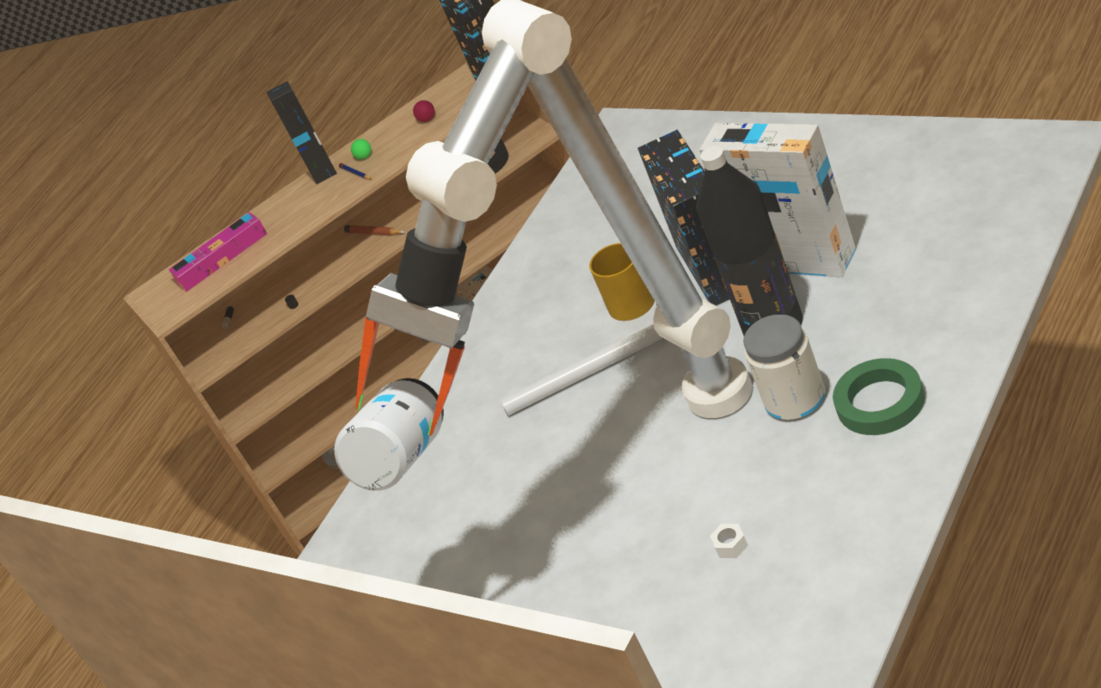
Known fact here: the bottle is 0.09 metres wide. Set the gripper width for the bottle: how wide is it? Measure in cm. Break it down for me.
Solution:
Real span = 9.0 cm (as stated)
So the width is 9.0 cm.
